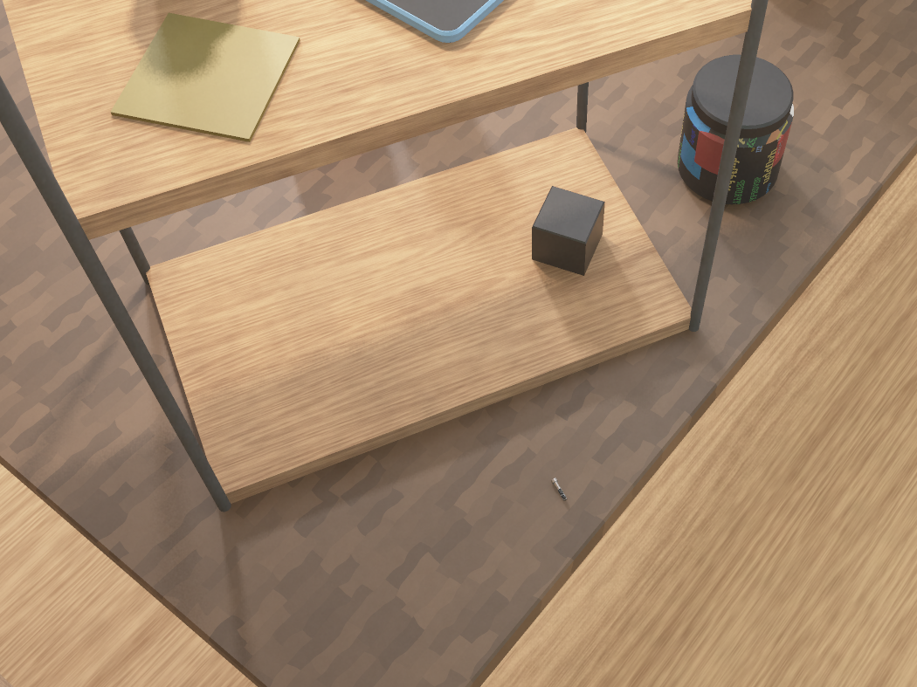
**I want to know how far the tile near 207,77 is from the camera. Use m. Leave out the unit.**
0.625

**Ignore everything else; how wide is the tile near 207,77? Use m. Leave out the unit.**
0.076

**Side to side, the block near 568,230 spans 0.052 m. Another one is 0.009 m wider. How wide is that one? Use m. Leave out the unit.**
0.061

